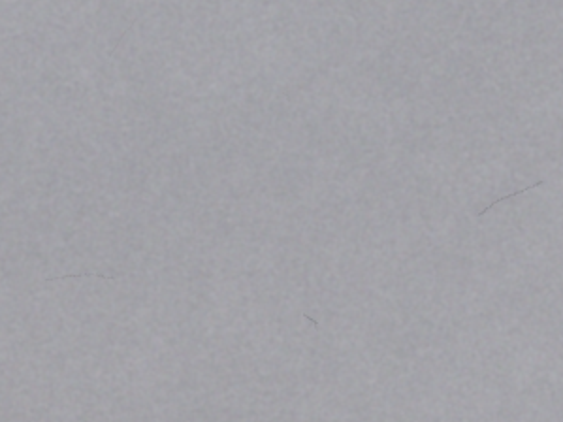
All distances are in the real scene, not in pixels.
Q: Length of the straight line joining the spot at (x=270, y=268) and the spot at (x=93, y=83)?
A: About 1.5 inches
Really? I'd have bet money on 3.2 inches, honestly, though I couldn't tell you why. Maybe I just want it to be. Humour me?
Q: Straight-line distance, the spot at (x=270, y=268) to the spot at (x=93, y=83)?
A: About 1.5 inches
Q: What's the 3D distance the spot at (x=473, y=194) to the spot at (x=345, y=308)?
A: About 1 inch
